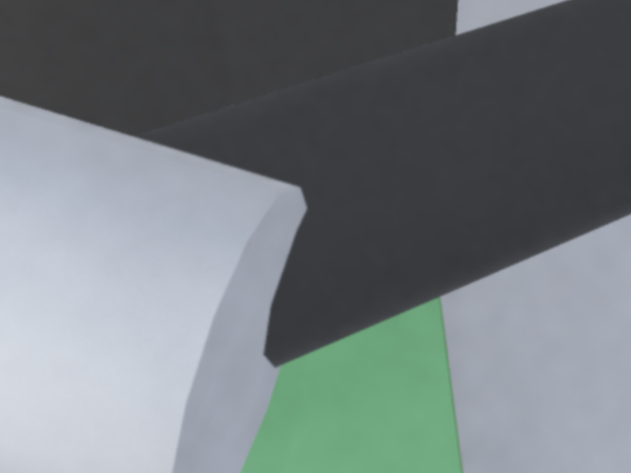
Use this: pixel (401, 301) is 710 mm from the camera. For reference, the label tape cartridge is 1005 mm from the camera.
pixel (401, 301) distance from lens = 710 mm
